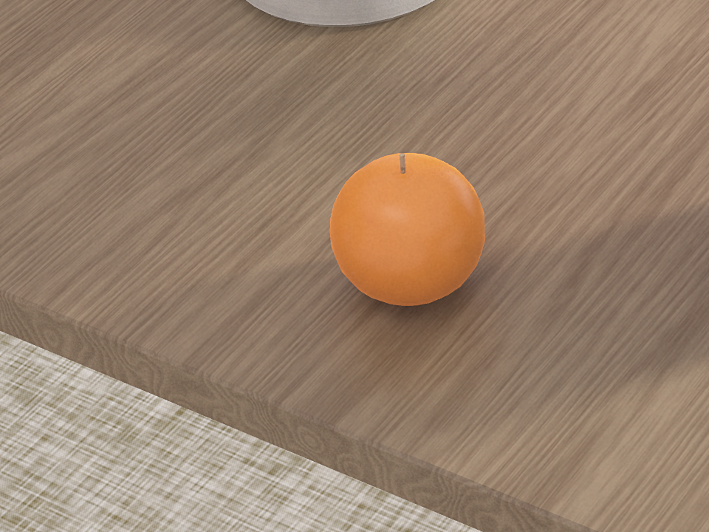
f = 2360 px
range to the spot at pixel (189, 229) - 1207 millimeters
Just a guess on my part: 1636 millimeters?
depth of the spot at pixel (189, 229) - 1207 millimeters
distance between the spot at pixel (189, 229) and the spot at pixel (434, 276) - 157 millimeters
